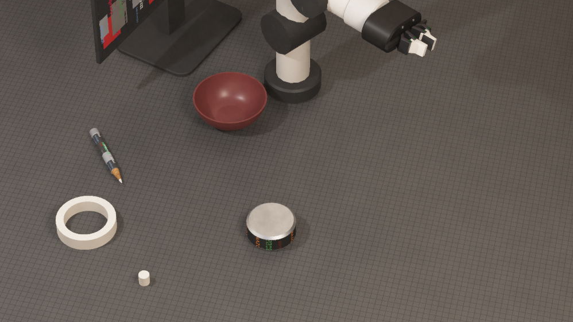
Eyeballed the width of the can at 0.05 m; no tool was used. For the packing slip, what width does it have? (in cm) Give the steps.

Distance from the camera ≈ 284.2 cm
Endpoints: (246, 226), (295, 226)
Span in the image = 295 − 246 = 49 px
Focal length ≈ 1670 px
True span = distance from the camera × span in the image ÷ focal length = 284.2 × 49 ÷ 1670 = 8.3 cm
